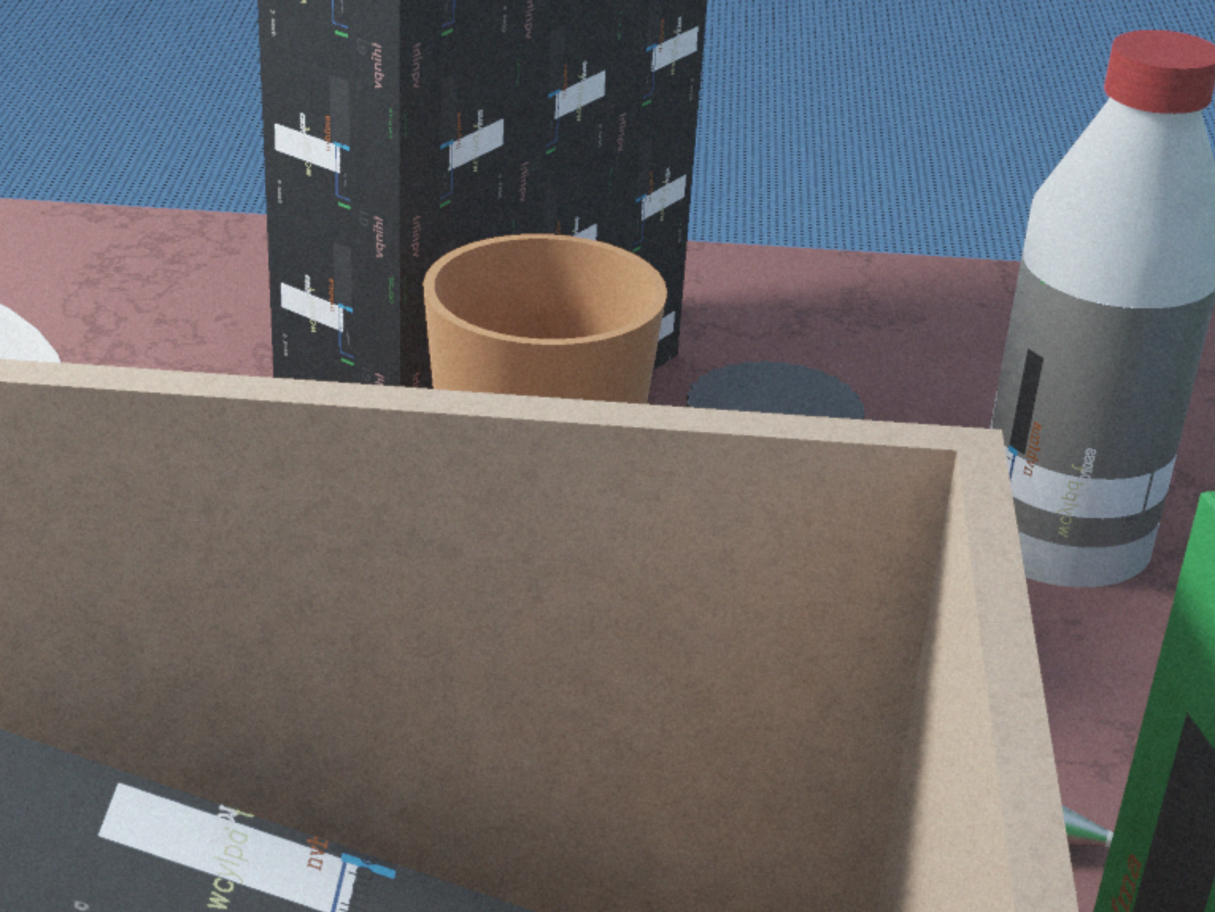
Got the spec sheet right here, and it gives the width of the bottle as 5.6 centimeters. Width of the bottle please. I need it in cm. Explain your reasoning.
Actual size = 5.6 cm (given)
Answer: 5.6 cm
